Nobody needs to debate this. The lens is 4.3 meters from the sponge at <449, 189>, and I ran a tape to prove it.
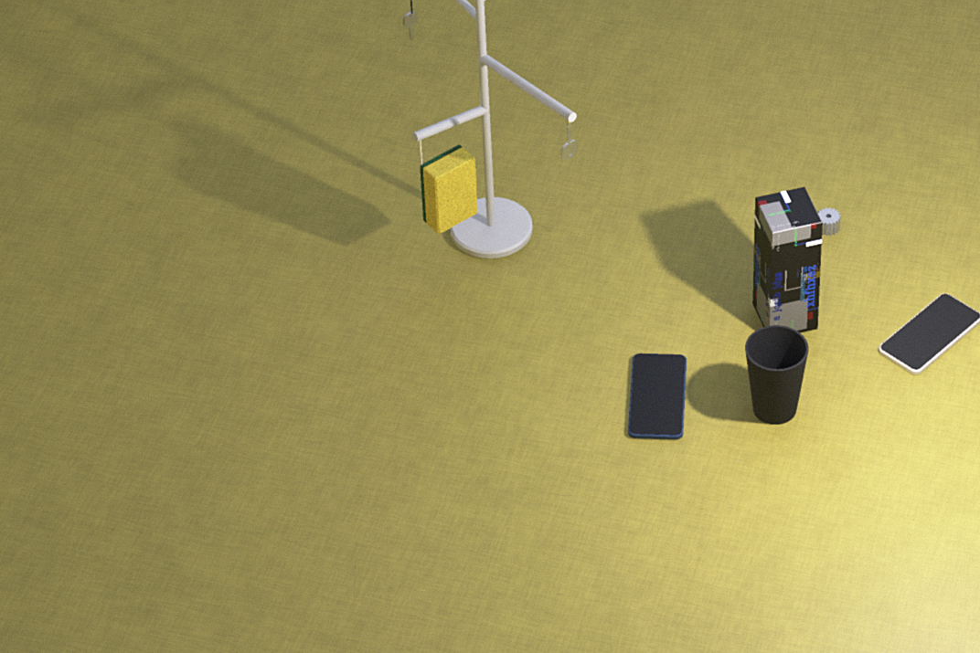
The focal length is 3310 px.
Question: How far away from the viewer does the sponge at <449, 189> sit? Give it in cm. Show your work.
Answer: Distance ~ 430.0 cm (given)
Answer: 430.0 cm
